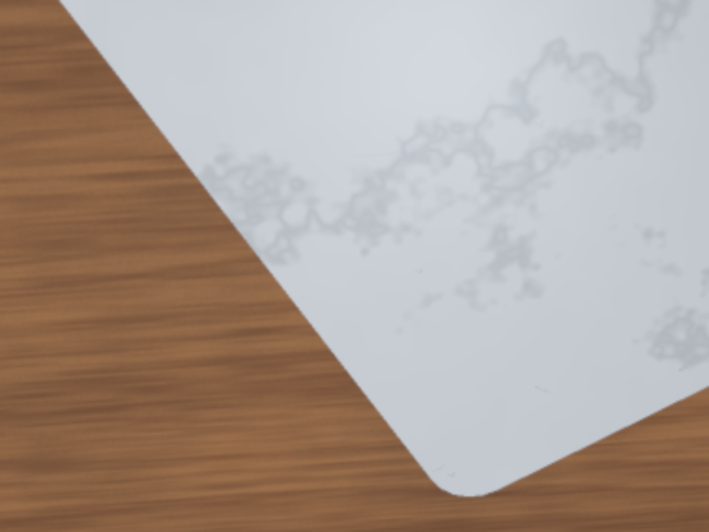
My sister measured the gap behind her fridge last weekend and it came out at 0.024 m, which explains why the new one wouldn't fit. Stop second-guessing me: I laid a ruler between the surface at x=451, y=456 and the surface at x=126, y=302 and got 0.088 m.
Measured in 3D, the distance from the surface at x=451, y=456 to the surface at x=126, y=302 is 0.088 m.
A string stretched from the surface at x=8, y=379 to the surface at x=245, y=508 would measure 0.067 m.
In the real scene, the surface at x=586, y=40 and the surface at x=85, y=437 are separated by 0.148 m, point to point.
